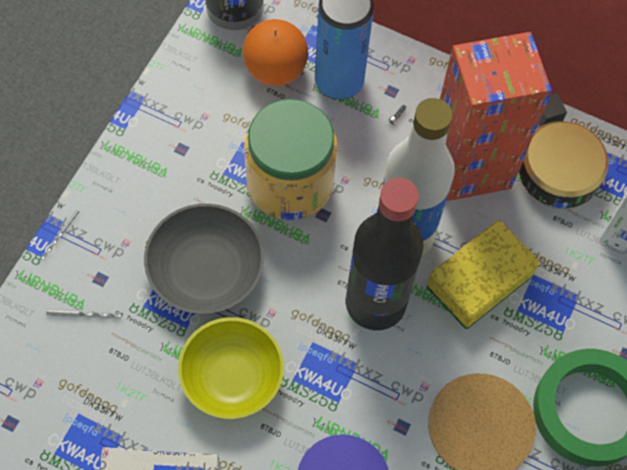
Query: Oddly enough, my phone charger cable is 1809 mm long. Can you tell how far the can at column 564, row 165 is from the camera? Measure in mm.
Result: 1147 mm
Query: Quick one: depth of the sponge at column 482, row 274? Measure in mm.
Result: 1096 mm
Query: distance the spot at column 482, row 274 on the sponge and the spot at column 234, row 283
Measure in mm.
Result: 237 mm
